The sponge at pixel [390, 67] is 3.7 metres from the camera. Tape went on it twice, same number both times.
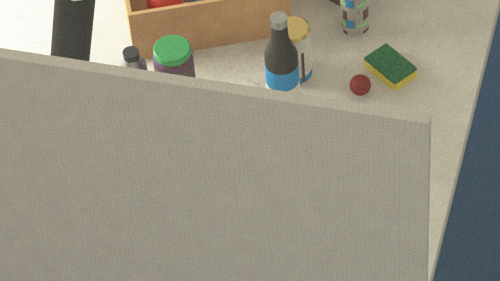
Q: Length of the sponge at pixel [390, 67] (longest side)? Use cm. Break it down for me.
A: Depth ≈ 370.0 cm (from the question)
Edges: (372, 51), (408, 82)
Span in pixels = √((408 - 372)² + (82 - 51)²) = 48 px
Focal length ≈ 2020 px
Real span = depth × span in pixels / focal length = 370.0 × 48 / 2020 = 8.8 cm
